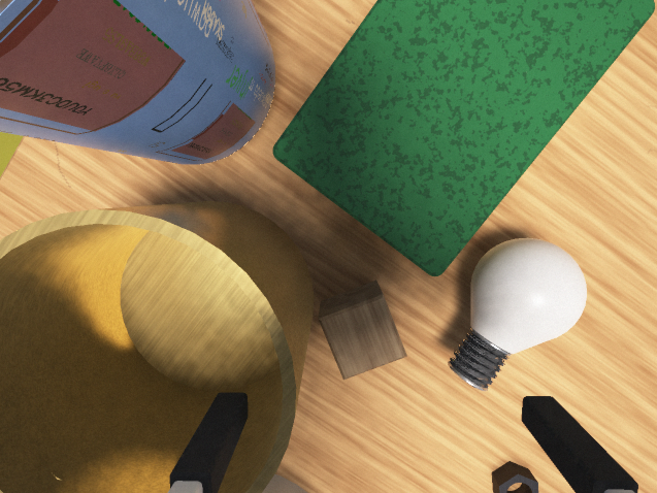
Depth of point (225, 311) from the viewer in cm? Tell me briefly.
16.2 cm.
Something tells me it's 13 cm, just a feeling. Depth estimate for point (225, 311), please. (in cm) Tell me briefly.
Roughly 16.2 cm.
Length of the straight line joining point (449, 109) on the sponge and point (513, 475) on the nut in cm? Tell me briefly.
Somewhere around 14.9 cm.
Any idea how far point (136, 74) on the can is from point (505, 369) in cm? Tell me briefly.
My estimate is 16.7 cm.
